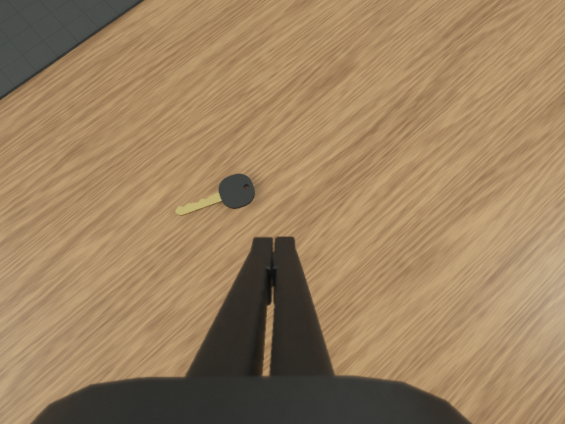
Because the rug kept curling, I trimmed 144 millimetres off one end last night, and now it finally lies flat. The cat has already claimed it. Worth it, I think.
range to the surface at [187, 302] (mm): 264
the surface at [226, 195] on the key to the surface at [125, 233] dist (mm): 76
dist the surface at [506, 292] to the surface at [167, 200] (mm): 241
